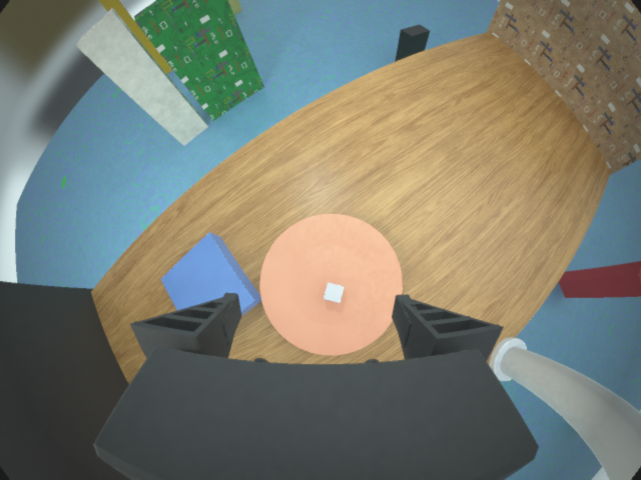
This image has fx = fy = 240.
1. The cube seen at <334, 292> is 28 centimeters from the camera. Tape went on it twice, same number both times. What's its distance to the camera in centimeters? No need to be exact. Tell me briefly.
It's 28 centimeters away.
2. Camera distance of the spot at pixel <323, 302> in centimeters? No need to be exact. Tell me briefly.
It's 30 centimeters away.
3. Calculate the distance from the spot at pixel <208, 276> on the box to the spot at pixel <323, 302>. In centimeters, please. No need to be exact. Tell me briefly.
15 centimeters
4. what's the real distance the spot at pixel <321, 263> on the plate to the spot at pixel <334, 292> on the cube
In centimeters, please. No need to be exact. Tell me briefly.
I get 4 centimeters.
